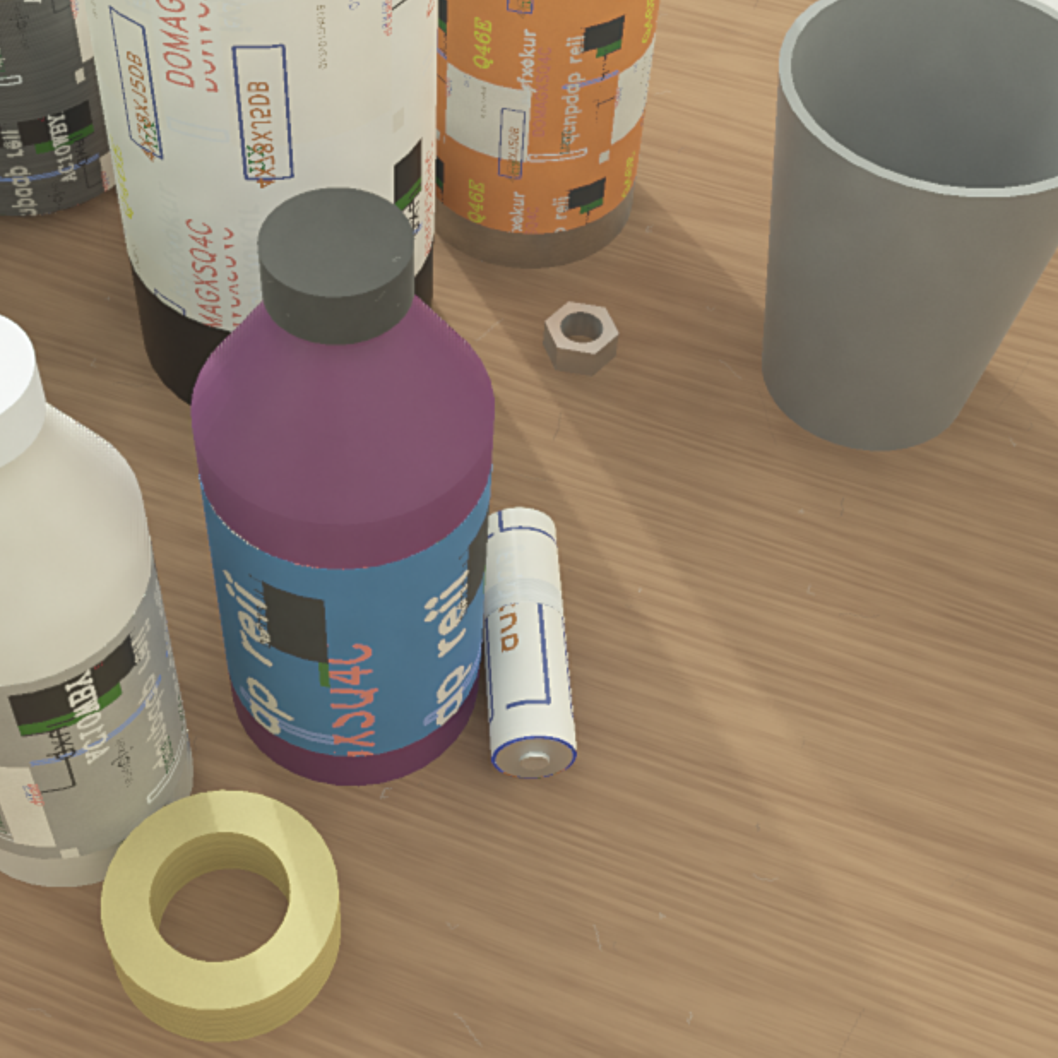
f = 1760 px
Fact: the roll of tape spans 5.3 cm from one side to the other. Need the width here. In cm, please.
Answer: 5.3
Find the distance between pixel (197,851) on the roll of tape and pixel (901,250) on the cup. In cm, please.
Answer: 22.2
